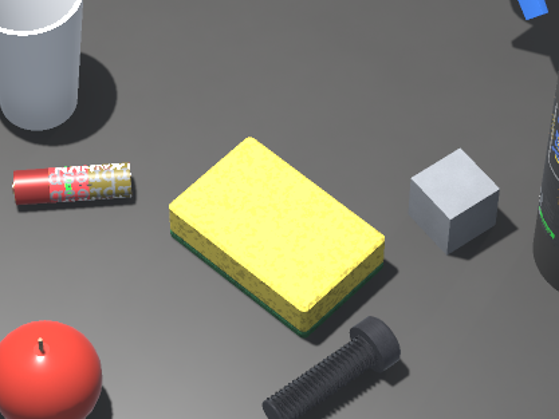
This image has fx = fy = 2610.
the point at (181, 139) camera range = 160 cm
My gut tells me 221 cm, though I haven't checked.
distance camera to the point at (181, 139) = 160 cm
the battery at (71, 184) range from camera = 156 cm
